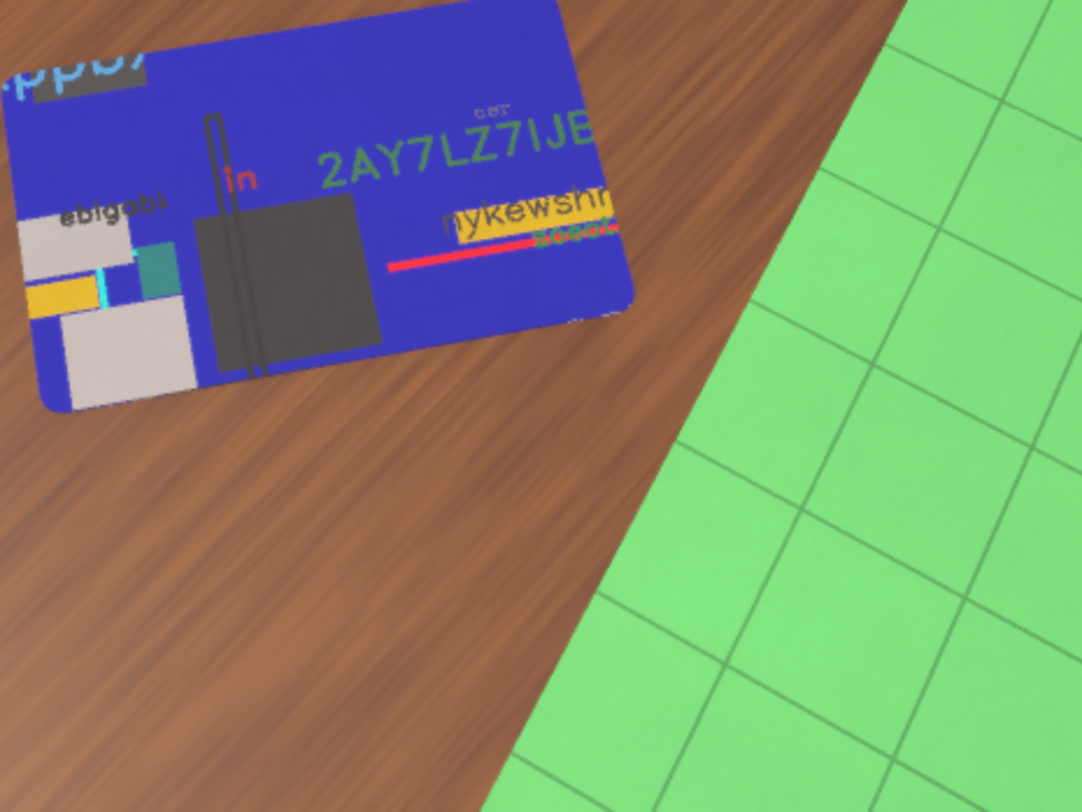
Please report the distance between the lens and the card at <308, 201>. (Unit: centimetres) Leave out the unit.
25.2

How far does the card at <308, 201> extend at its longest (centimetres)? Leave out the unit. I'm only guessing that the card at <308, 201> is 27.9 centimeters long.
8.5

